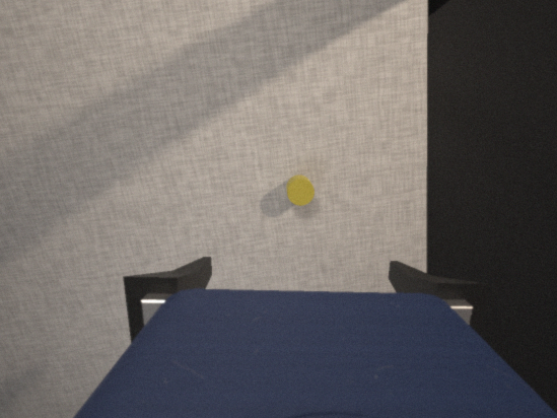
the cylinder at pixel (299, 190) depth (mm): 461
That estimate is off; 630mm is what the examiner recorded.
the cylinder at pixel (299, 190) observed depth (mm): 630
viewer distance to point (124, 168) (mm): 680
